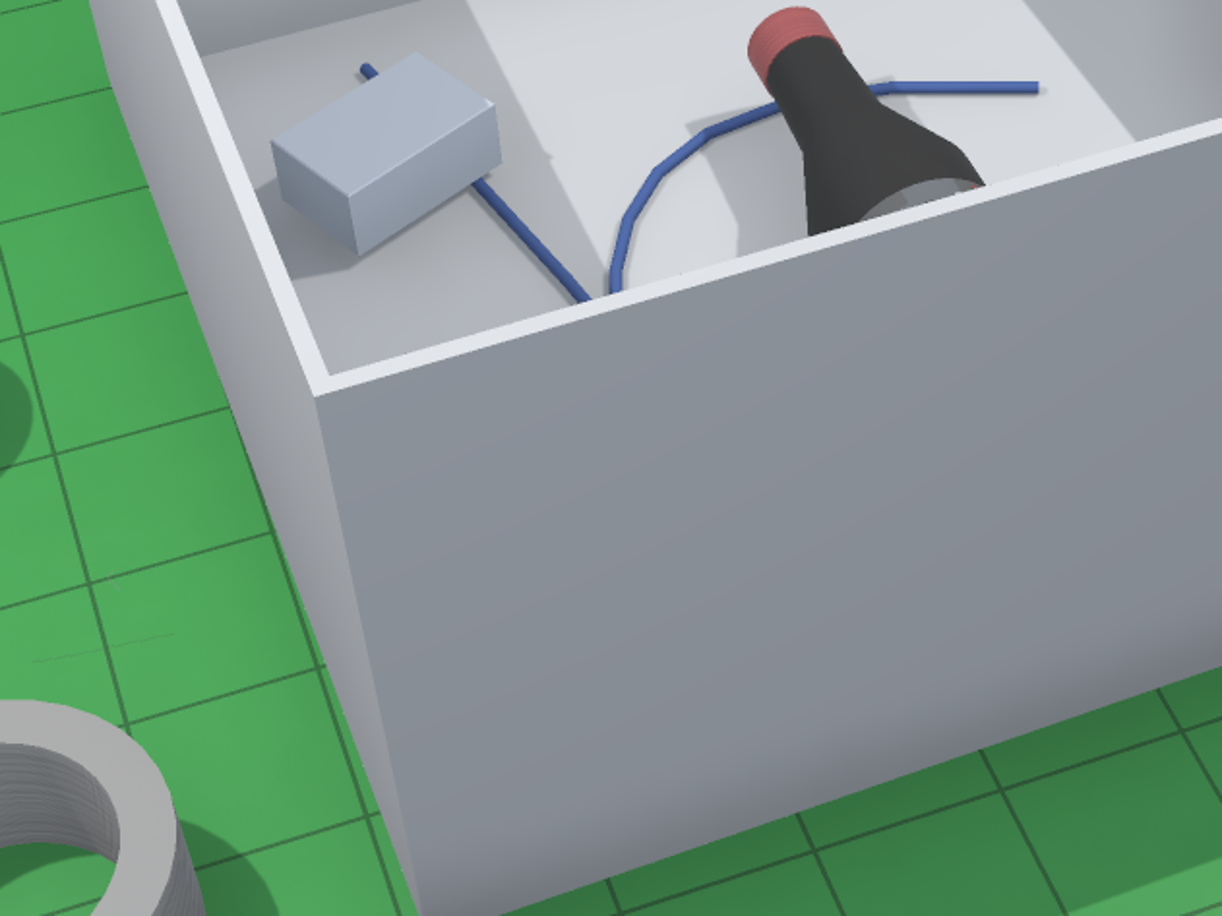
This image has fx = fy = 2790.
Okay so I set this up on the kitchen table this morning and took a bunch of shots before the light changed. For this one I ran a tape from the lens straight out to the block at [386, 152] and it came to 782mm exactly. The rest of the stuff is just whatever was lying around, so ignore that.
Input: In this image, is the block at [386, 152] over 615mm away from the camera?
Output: Yes.
